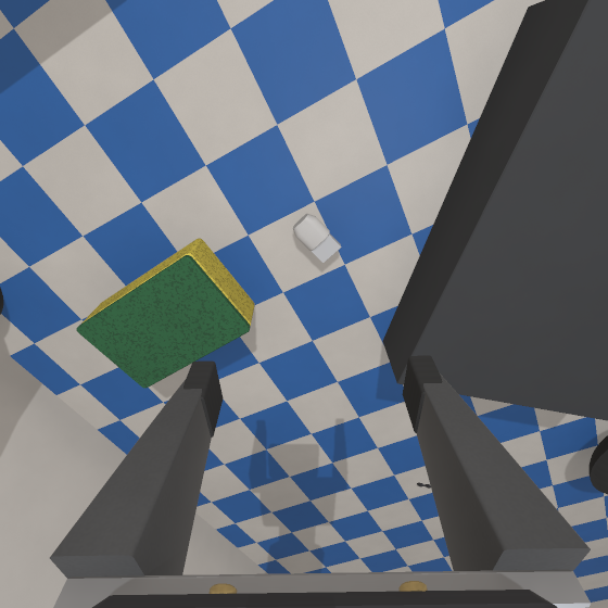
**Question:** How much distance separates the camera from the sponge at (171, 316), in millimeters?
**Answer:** 264 mm.

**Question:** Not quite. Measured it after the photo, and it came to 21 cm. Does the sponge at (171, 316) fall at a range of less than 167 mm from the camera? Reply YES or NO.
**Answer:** NO.

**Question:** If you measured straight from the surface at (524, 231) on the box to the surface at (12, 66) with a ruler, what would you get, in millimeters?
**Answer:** 264 mm.

